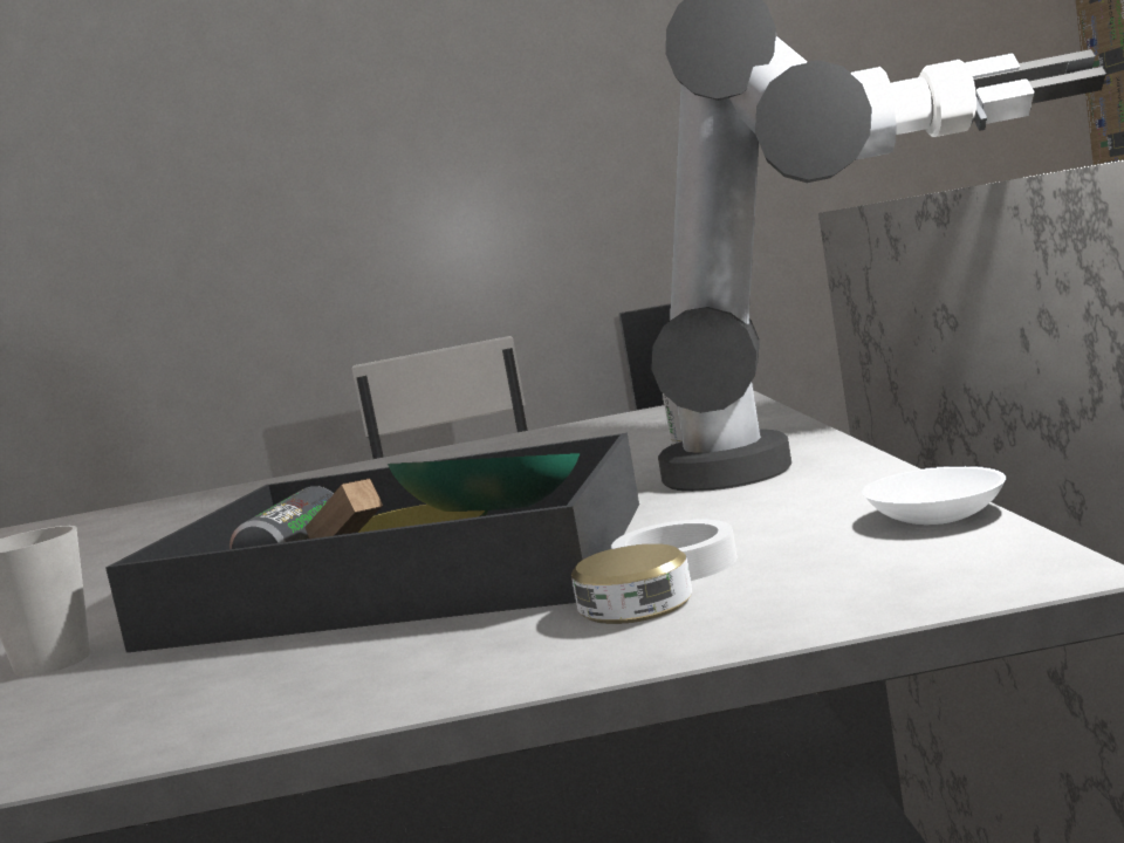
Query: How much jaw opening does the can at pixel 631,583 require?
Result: Looks like 8.2 centimetres.
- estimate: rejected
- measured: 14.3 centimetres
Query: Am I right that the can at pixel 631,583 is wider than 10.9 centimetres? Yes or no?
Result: yes
